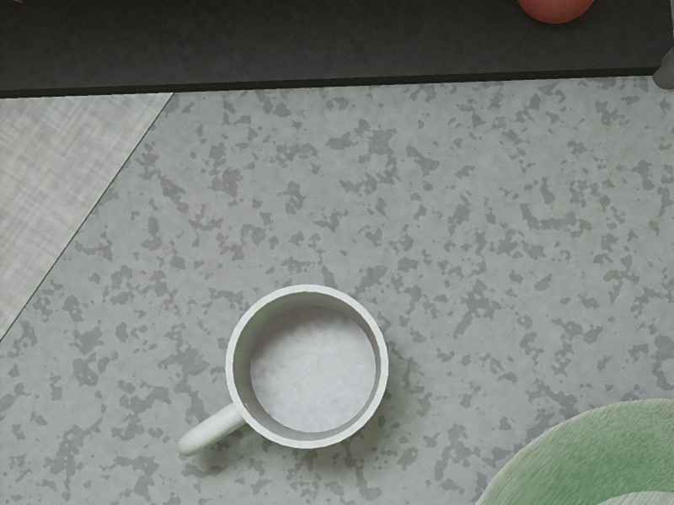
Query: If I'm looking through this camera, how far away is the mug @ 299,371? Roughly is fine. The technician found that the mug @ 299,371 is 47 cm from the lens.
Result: 47 cm.
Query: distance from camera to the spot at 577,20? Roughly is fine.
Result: 48 cm.
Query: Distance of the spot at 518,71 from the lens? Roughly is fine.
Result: 48 cm.
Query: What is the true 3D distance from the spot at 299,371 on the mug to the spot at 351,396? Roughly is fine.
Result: 3 cm.
